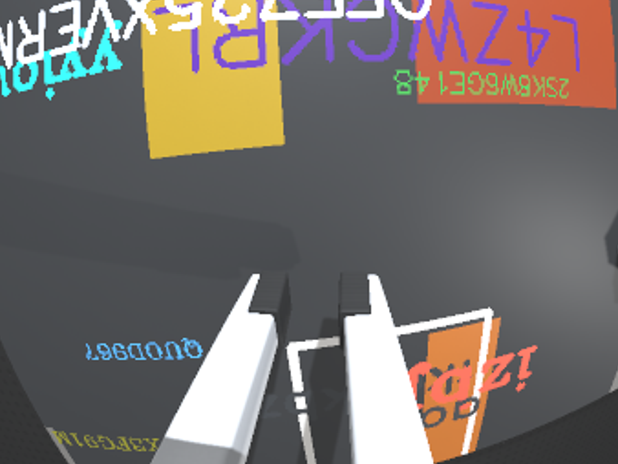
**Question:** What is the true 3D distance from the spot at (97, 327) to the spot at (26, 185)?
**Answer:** approx. 5.5 cm

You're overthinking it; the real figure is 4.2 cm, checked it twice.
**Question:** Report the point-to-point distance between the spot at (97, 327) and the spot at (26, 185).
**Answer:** 4.2 cm

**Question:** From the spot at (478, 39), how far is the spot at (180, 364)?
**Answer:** approx. 11.5 cm

